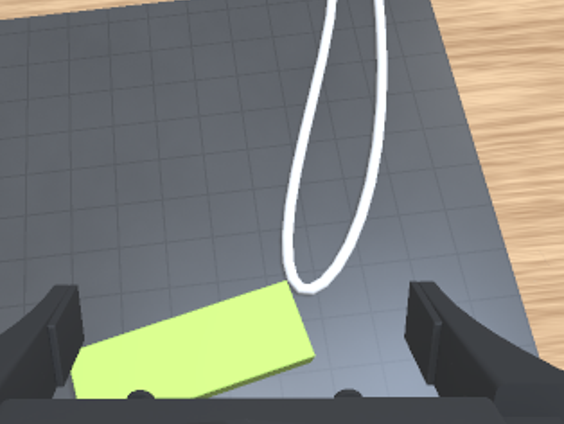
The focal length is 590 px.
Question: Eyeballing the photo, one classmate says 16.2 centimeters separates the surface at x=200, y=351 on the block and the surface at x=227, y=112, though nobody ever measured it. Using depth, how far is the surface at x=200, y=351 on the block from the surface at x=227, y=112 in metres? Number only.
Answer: 0.142

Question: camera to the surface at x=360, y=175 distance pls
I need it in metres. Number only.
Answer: 0.331

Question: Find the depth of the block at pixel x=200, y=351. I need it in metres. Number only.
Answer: 0.268

